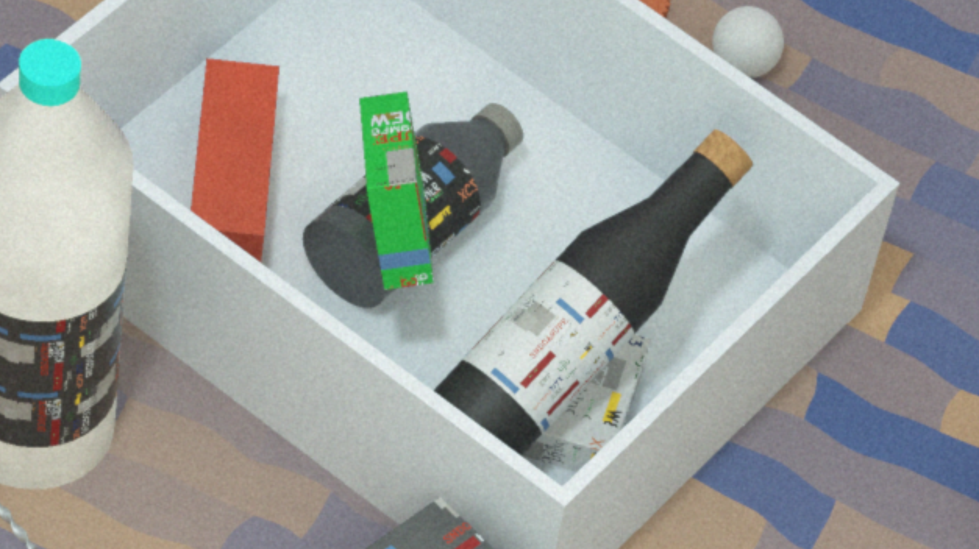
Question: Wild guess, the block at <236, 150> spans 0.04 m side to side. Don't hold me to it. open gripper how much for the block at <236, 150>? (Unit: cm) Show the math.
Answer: Depth ≈ 241.8 cm
Endpoints: (197, 156), (270, 163)
Apparent size = √((270 - 197)² + (163 - 156)²) = 73 px
Focal length ≈ 4290 px
True size = depth · apparent size / focal length = 241.8 · 73 / 4290 = 4.1 cm
